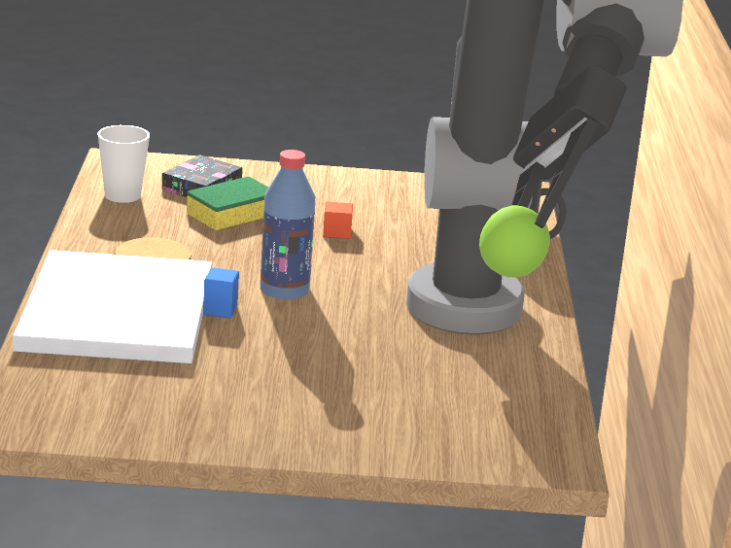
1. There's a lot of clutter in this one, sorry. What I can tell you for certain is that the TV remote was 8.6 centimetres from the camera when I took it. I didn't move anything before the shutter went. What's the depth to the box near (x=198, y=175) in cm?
246 cm.
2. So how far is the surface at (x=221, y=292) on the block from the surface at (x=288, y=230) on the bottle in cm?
11 cm.
